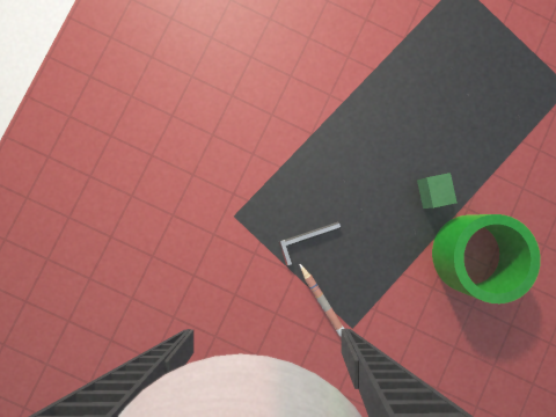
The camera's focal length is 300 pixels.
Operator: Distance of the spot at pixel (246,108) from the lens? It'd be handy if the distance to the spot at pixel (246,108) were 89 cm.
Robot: 38 cm.
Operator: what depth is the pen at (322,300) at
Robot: 35.9 cm.
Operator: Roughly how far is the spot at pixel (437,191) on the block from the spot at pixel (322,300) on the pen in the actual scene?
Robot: 18.6 cm.
